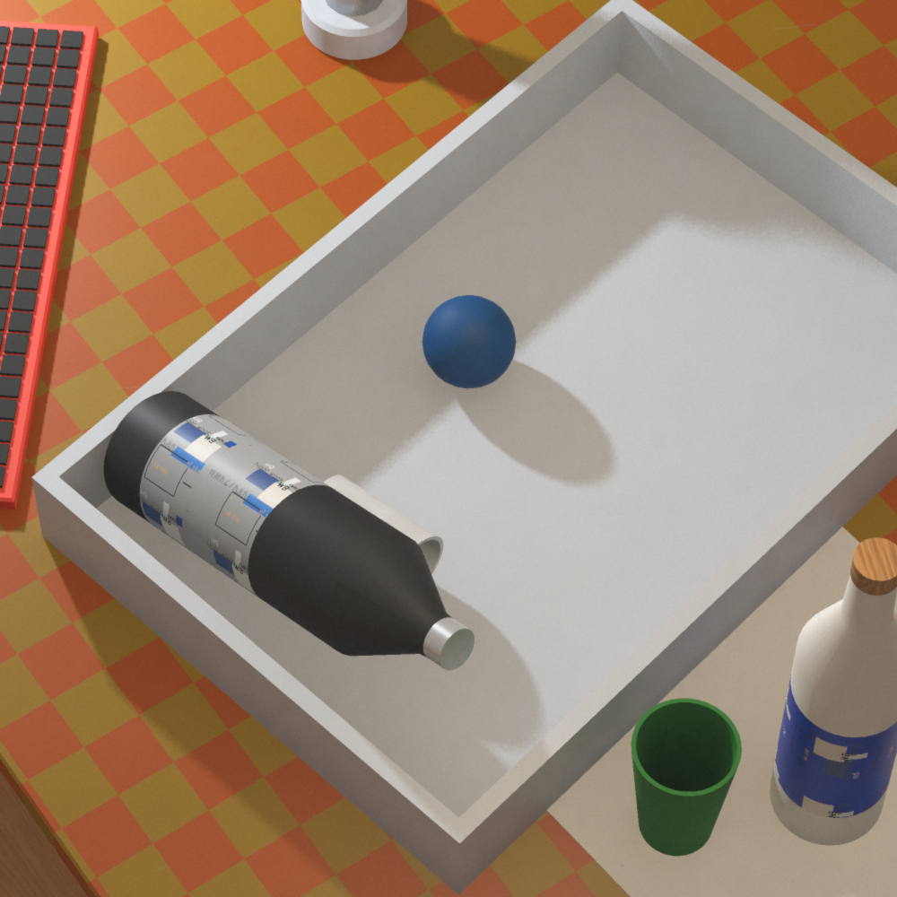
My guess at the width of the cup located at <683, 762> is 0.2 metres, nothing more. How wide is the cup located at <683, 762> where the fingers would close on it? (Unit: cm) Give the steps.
Distance ≈ 212.3 cm
Opposite edges: (634, 776), (733, 776)
Size in pixels = 733 − 634 = 99 px
Focal length ≈ 3350 px
True size = distance × size in pixels / focal length = 212.3 × 99 / 3350 = 6.3 cm
